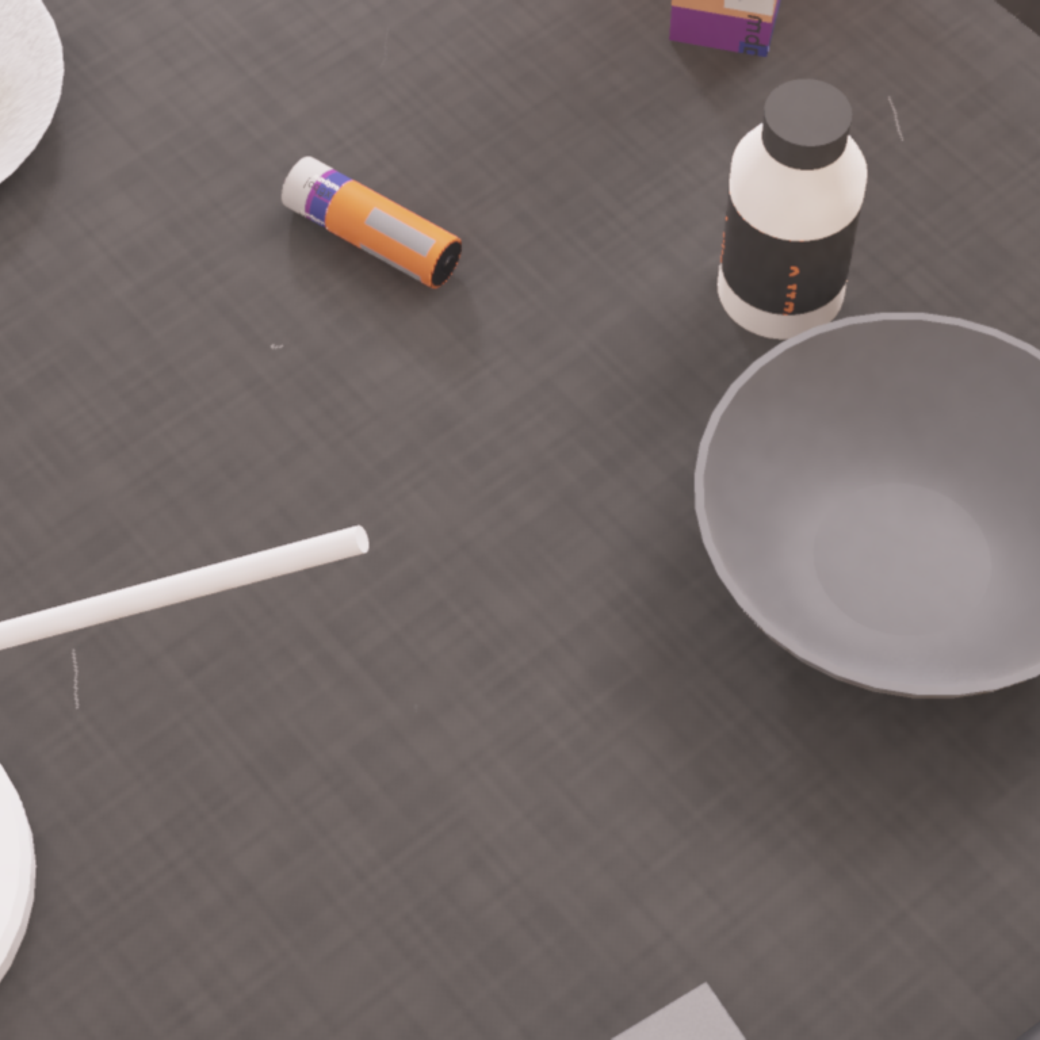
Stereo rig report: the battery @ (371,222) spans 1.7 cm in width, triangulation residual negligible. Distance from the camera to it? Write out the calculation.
Physical size ≈ 1.7 cm (your figure)
Edge pixels: (358, 245), (384, 198)
Size in pixels = sqrt((384 - 358)^2 + (245 - 198)^2) = 54 px
Focal length ≈ 2380 px
Depth = focal length * physical size / size in pixels = 2380 * 1.7 / 54 = 74.9 cm
